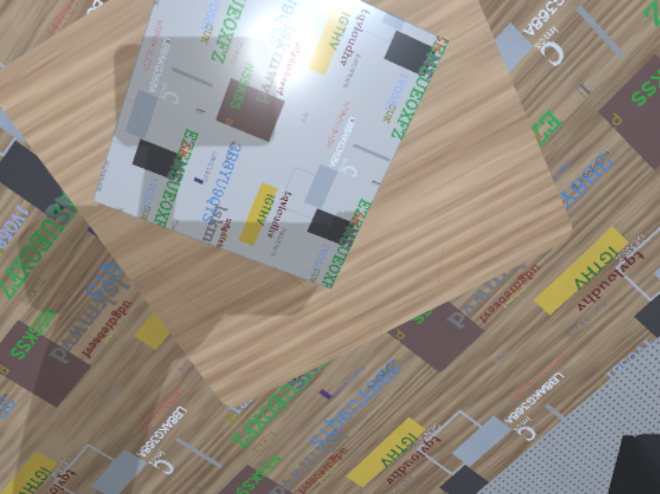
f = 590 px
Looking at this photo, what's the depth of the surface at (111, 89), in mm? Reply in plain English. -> The camera is separated from the surface at (111, 89) by 367 millimeters.
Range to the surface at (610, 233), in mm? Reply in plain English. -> The depth of the surface at (610, 233) is 427 millimeters.
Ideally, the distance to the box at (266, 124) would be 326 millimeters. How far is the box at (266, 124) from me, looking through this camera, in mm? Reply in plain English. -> The camera sees the box at (266, 124) at a depth of 323 millimeters.
